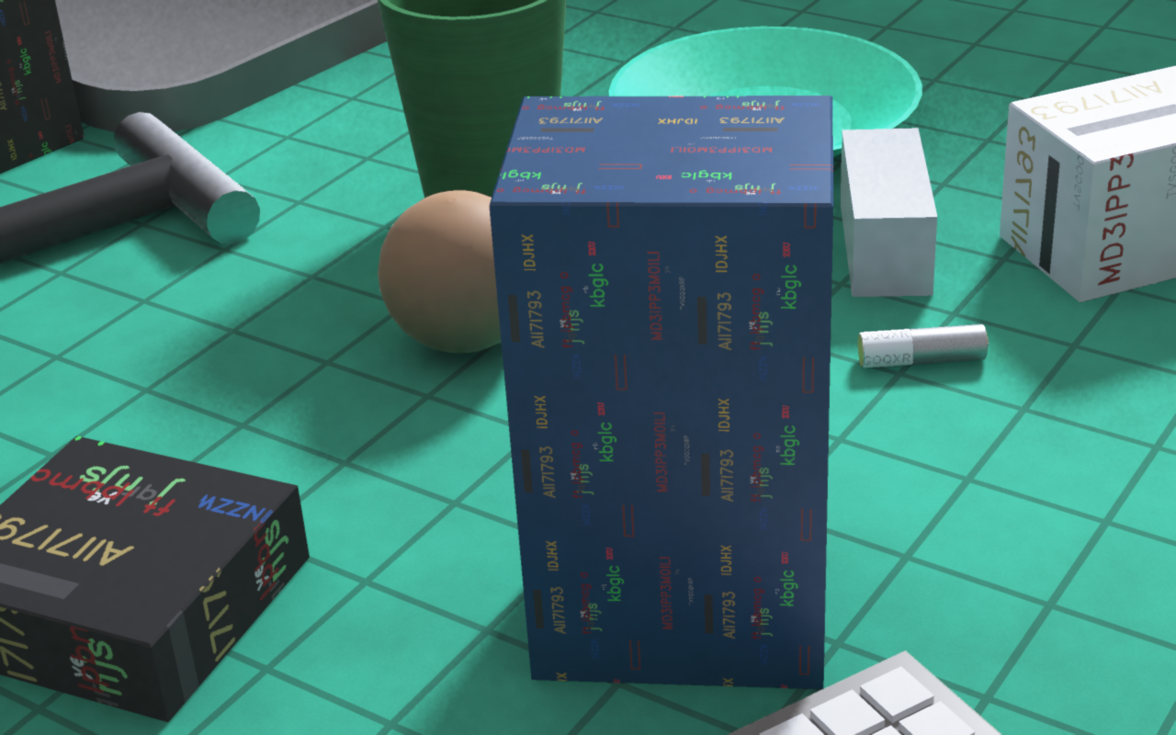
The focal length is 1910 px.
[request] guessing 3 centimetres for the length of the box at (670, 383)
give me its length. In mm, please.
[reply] 188mm.
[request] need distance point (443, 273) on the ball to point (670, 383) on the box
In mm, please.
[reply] 218mm.
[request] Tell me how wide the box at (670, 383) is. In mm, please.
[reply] 95mm.
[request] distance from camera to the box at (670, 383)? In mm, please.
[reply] 556mm.
